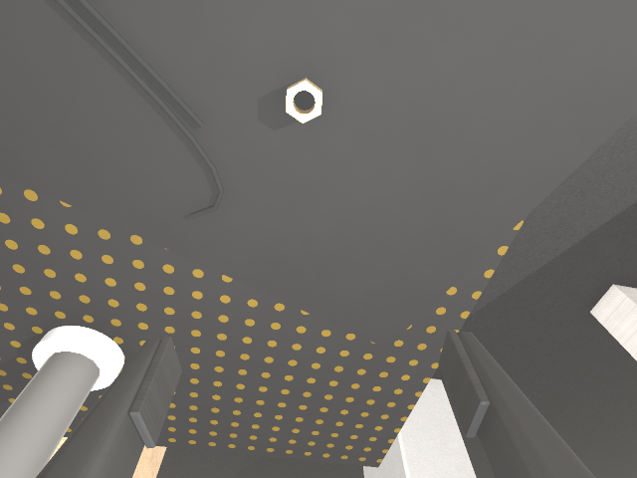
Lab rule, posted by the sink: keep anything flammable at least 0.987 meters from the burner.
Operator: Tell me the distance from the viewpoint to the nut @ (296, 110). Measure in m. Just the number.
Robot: 0.254
